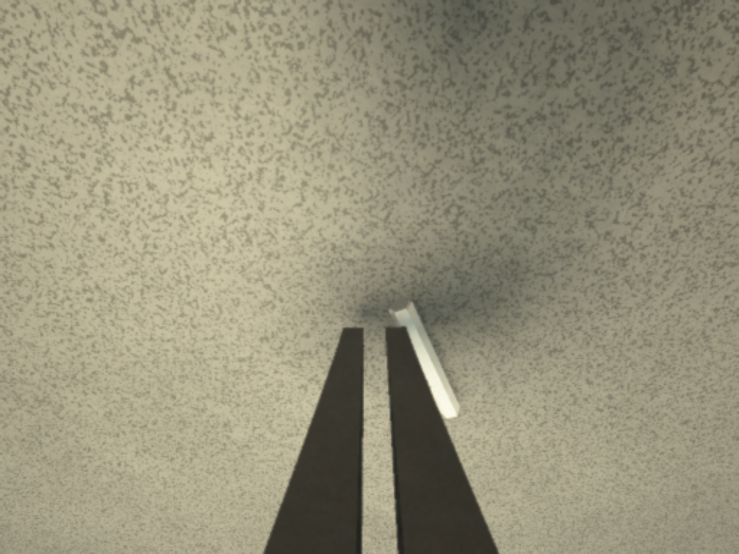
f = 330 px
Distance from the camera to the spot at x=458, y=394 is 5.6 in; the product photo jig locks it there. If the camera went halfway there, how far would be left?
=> 2.8 in
